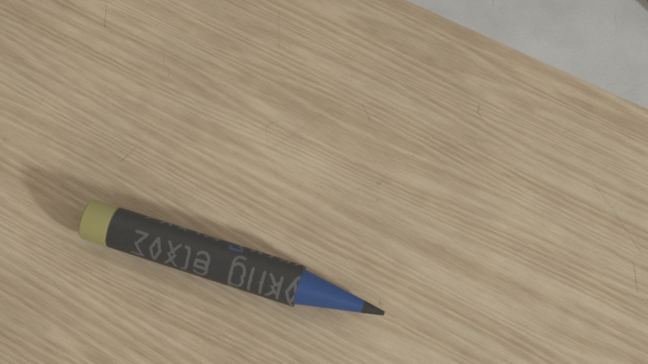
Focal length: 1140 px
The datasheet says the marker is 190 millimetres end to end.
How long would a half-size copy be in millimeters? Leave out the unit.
95

